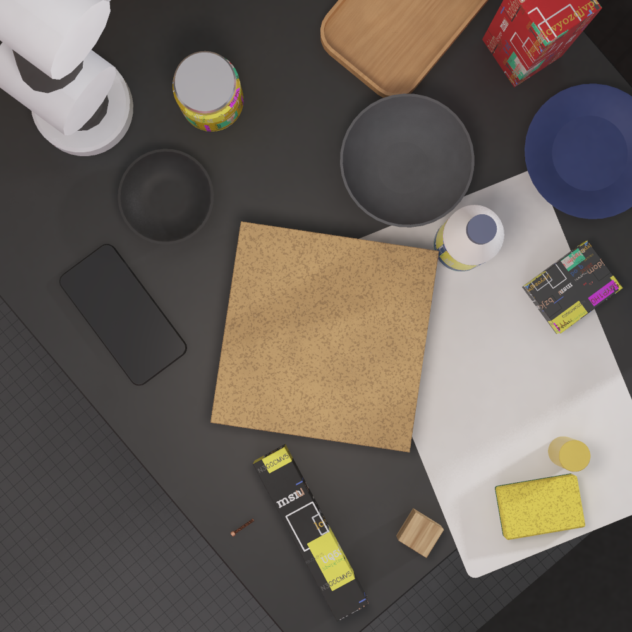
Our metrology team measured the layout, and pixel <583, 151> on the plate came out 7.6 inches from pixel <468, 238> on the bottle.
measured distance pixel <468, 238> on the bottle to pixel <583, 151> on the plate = 7.6 inches
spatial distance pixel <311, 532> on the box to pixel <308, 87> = 15.2 inches
